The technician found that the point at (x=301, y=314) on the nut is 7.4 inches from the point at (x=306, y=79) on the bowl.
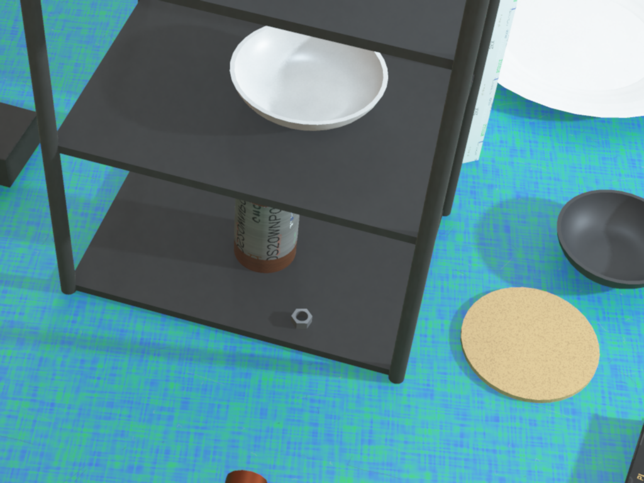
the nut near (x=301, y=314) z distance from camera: 37.4 inches.
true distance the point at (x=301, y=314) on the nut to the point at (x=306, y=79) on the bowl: 7.4 inches.
